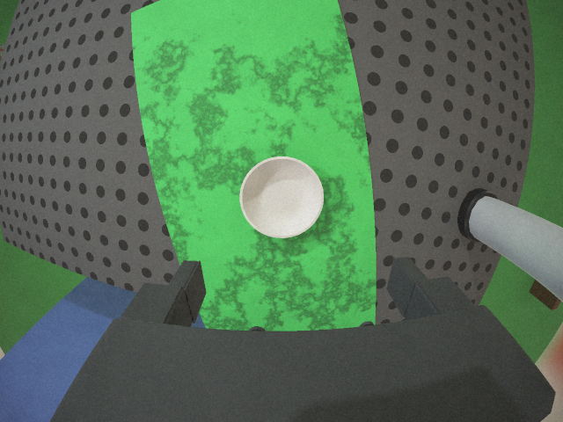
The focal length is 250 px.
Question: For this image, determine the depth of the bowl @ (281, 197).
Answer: Roughly 321mm

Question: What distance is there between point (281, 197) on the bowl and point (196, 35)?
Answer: Roughly 250mm

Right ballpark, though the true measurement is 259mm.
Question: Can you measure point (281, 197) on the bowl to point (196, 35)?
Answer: 259mm

